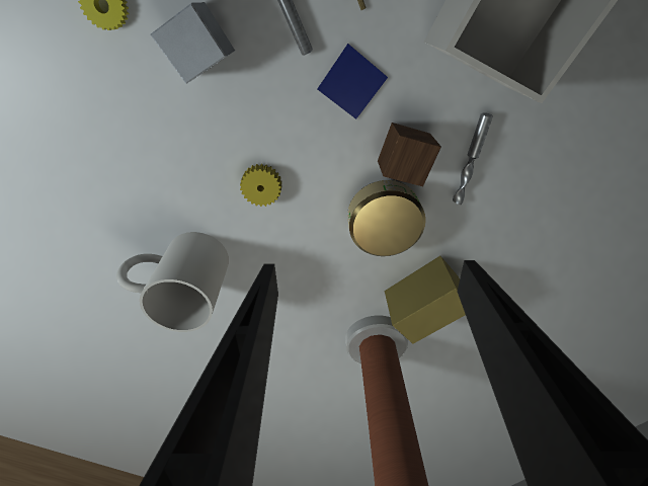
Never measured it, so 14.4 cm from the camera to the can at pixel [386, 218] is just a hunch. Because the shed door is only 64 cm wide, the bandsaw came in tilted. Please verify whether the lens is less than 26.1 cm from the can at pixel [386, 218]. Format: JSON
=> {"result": false}
